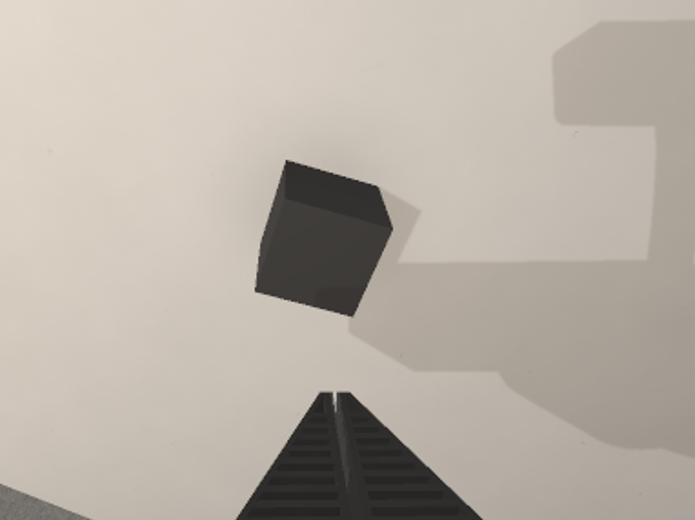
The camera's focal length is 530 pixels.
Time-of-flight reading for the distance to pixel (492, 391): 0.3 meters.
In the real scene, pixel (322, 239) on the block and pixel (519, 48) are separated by 0.102 meters, point to point.
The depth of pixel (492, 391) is 0.3 meters.
